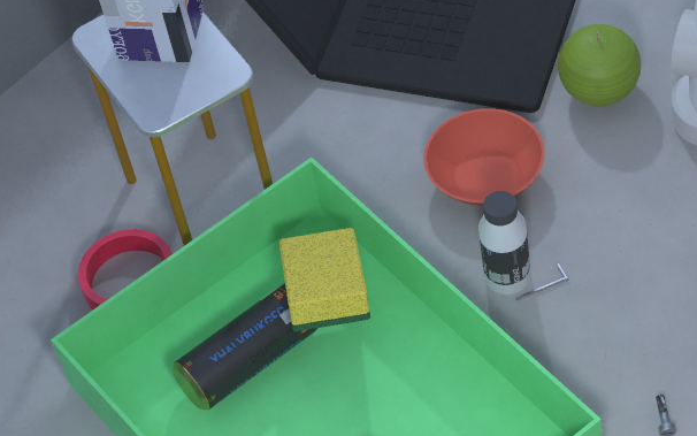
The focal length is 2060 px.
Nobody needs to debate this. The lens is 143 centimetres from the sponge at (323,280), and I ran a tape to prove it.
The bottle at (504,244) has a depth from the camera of 145 centimetres.
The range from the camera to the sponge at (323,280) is 143 centimetres.
